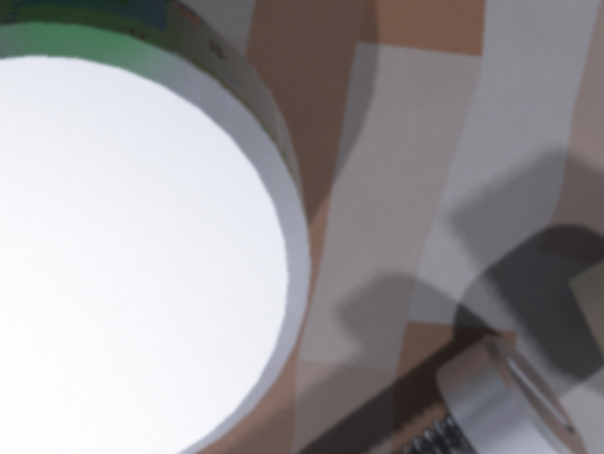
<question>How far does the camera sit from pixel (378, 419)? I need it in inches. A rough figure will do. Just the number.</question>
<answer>12</answer>
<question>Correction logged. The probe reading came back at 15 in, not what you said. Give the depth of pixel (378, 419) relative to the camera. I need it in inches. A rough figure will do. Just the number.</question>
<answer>15</answer>
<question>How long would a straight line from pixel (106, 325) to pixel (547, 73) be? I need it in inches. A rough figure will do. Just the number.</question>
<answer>4</answer>
